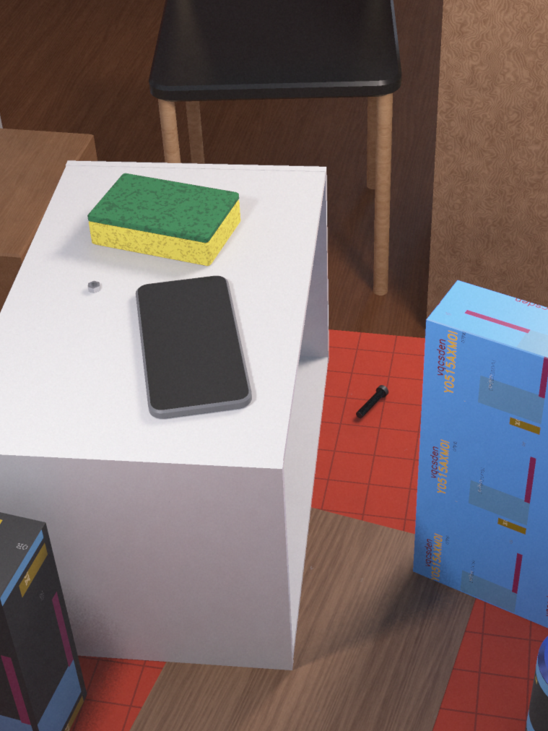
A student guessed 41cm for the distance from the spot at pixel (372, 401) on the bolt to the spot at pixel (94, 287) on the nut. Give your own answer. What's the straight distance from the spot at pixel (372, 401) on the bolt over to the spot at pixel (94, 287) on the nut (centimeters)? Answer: 34.6 cm
